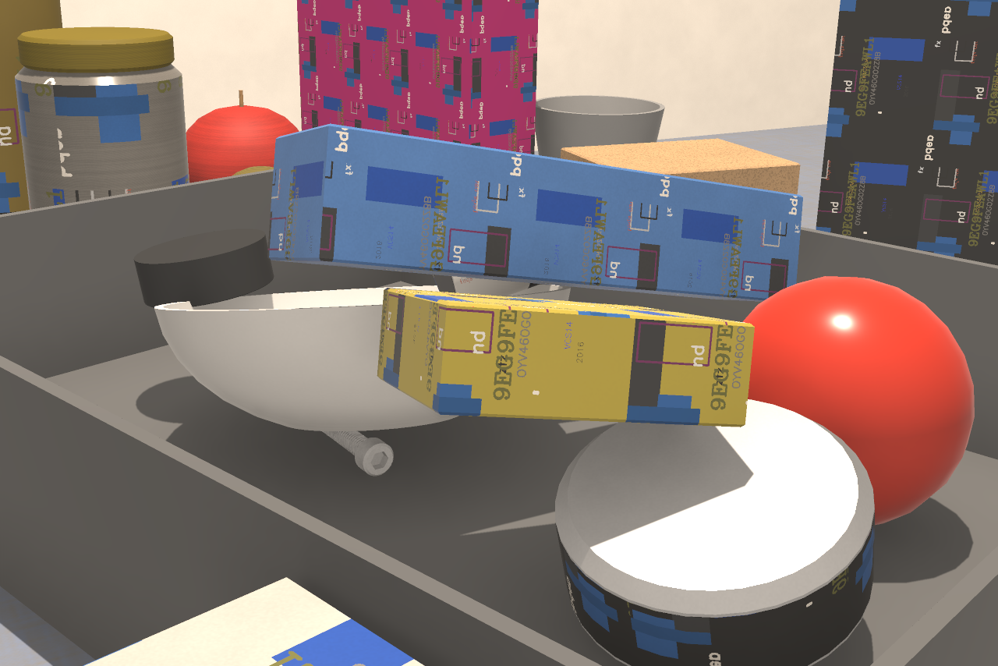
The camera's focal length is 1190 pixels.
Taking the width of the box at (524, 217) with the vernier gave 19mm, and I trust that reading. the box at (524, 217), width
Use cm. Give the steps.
Real size = 1.9 cm (your figure)
Answer: 1.9 cm
